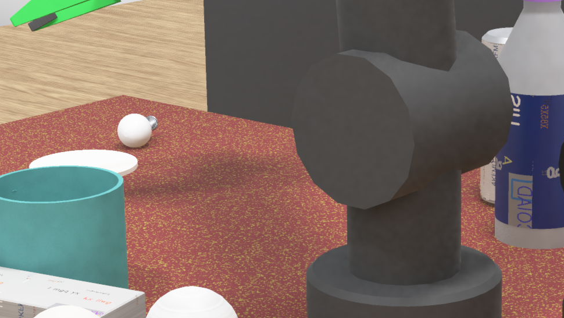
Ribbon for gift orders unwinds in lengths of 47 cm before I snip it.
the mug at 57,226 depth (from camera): 99.6 cm.
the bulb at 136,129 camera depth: 143.1 cm.
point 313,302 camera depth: 99 cm.
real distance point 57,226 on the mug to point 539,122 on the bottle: 34.9 cm.
